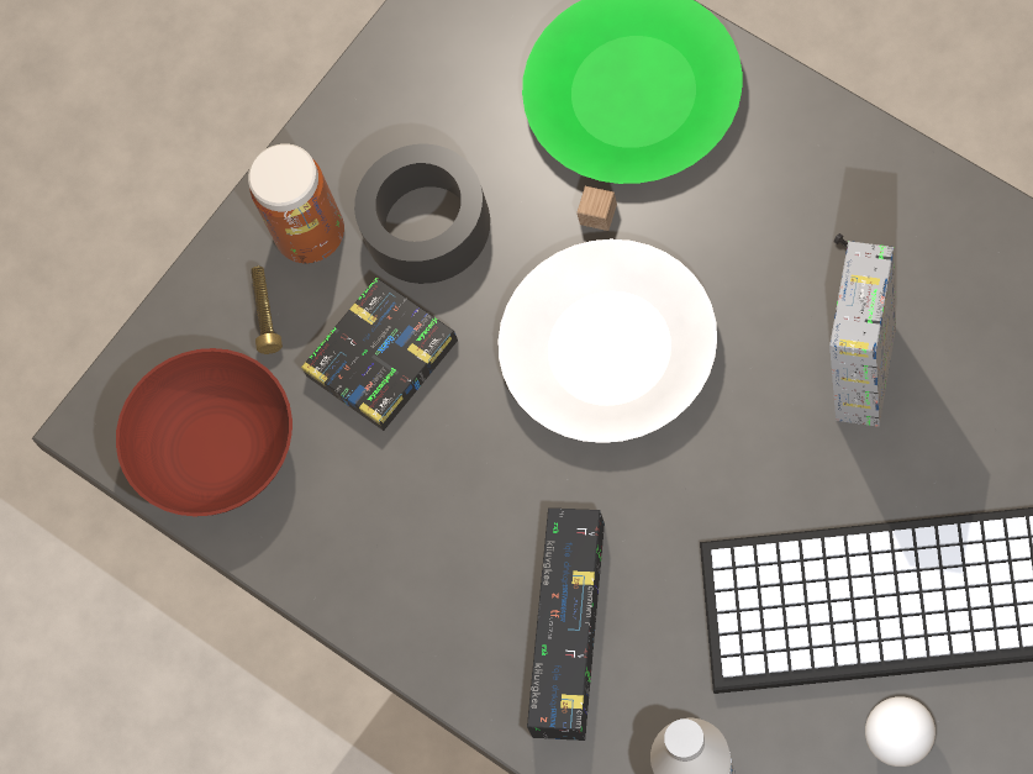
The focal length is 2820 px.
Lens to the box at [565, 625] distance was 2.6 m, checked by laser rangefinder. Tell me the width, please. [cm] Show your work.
Distance = 260.0 cm (from the question)
Endpoints: (537, 621), (594, 626)
Apparent size = sqrt((594 - 537)^2 + (626 - 621)^2) = 57 px
Physical size = distance * apparent size / focal length = 260.0 * 57 / 2820 = 5.3 cm
